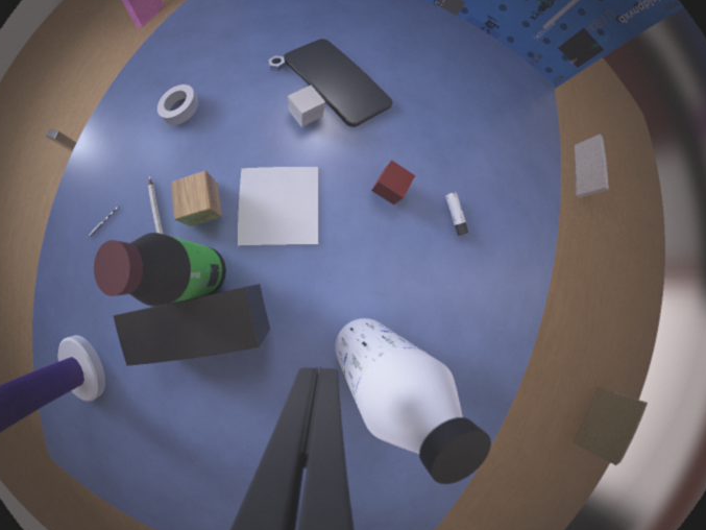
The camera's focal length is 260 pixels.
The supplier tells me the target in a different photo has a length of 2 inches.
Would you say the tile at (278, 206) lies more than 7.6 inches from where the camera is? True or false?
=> true
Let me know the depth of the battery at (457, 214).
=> 11.1 inches
